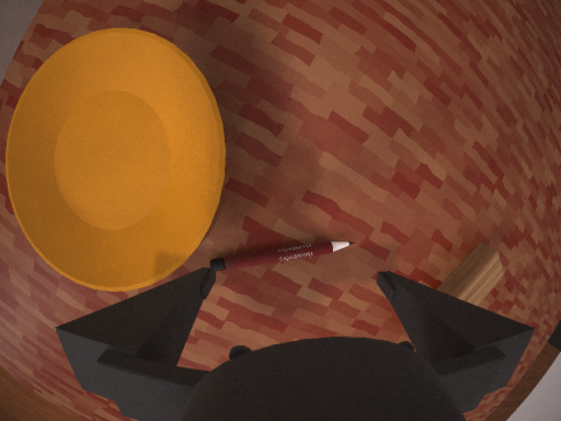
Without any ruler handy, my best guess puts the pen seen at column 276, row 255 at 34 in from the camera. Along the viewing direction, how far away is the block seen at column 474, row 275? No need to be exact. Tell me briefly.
Measured from the camera, the block seen at column 474, row 275 is 7 in away.

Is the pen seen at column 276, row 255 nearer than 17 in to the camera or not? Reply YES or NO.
YES

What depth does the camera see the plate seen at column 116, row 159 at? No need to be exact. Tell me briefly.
The camera sees the plate seen at column 116, row 159 at a depth of 6 in.

